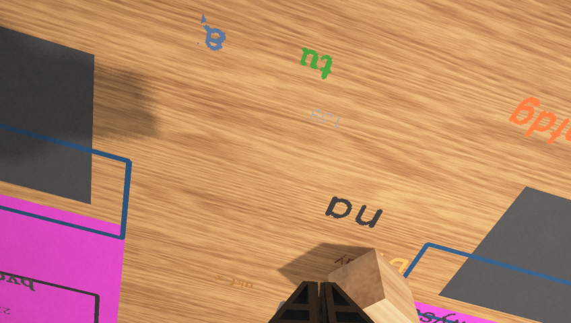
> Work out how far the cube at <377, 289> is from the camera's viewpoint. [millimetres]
180
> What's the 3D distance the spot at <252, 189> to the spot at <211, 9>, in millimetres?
86
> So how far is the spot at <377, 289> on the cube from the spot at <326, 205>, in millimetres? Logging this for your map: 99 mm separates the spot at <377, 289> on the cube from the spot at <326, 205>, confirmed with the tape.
99
